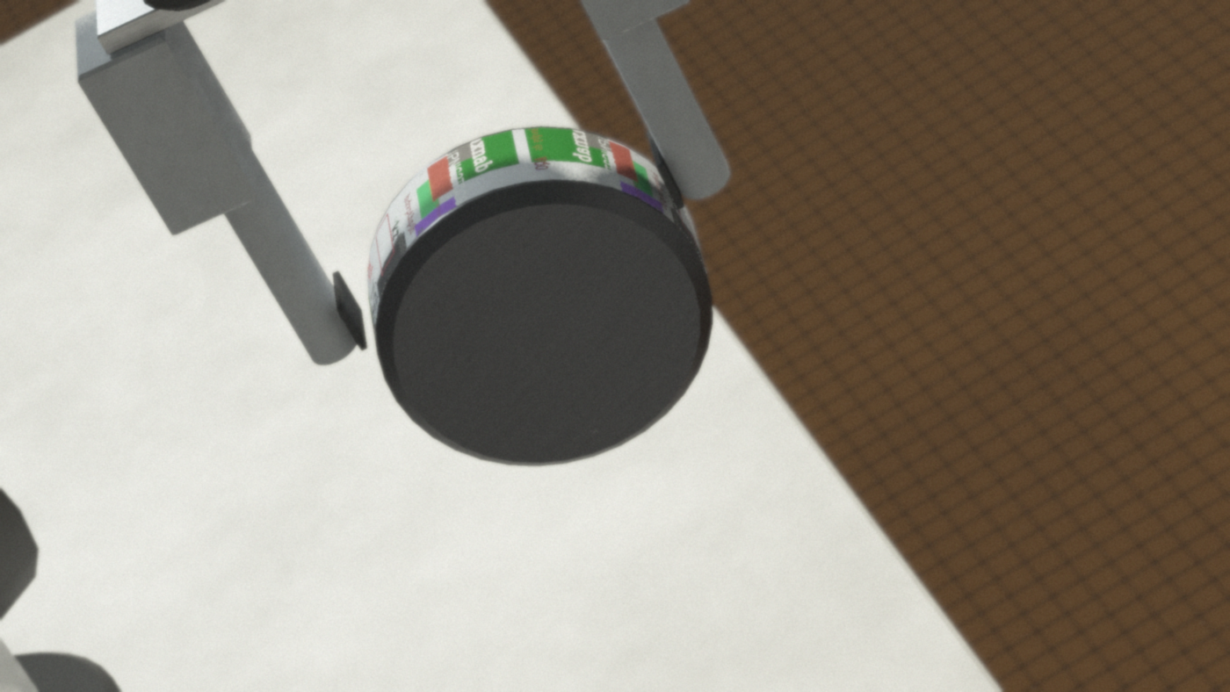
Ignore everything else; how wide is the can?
8.3cm
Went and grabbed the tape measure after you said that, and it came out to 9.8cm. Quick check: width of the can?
9.8cm
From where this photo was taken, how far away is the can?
113.7cm
